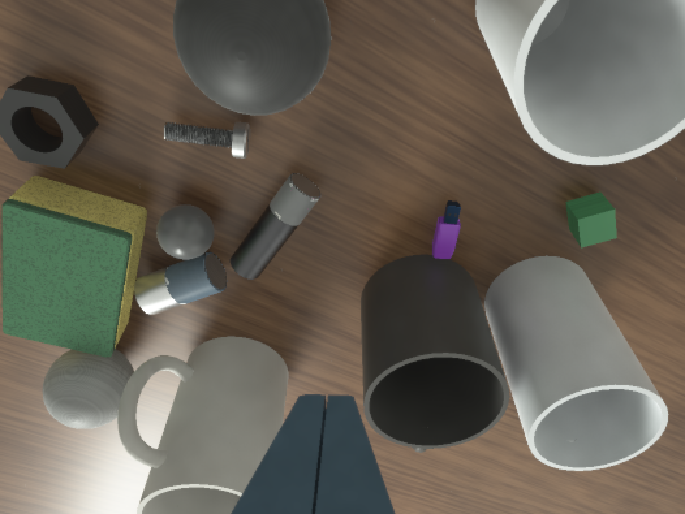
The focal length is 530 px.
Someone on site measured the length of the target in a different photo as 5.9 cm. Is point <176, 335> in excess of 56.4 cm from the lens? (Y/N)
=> N
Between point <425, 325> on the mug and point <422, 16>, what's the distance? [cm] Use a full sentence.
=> As the crow flies, point <425, 325> on the mug to point <422, 16> is 15.7 cm.
